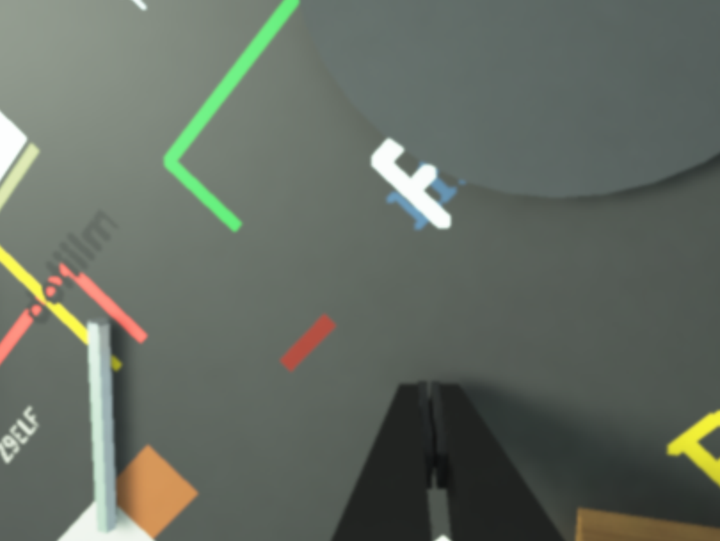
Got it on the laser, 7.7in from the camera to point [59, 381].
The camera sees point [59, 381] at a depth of 7.7in.
